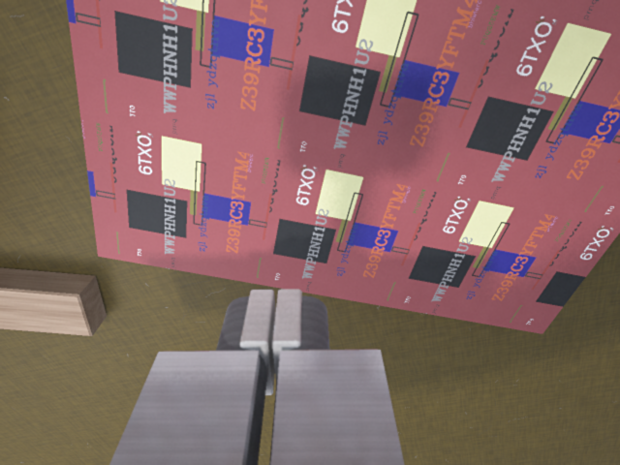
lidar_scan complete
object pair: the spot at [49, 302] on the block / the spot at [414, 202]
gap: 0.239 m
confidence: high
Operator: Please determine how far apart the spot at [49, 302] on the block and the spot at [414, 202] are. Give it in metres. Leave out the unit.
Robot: 0.239
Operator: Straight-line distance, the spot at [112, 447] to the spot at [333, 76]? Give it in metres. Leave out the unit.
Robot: 0.415
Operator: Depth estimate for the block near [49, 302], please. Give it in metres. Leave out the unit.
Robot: 0.237
